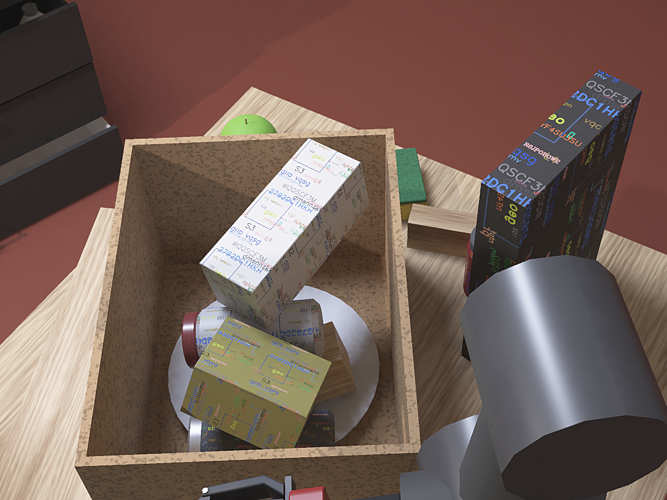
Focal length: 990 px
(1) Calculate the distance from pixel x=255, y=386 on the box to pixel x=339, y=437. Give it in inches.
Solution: 7.6
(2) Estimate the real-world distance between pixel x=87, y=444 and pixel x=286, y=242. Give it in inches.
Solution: 10.6
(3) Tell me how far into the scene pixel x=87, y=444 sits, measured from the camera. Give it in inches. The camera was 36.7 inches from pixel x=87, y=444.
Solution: 36.7
